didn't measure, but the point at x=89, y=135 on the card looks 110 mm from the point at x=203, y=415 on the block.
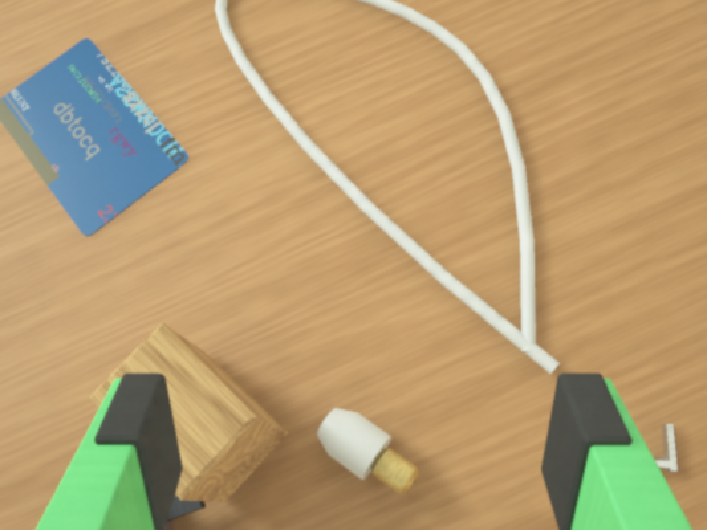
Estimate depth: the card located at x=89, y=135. 296 mm, roughly.
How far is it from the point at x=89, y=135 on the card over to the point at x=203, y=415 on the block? I'd say 153 mm.
